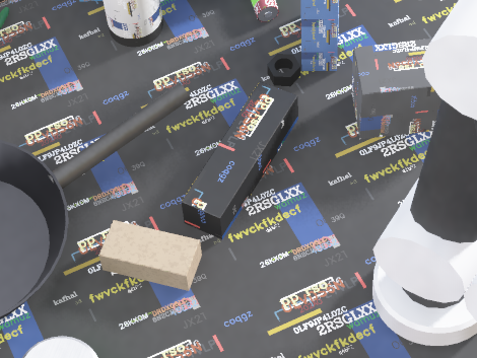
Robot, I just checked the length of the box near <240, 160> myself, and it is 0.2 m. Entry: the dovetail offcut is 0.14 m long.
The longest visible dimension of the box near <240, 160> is 0.2 m.
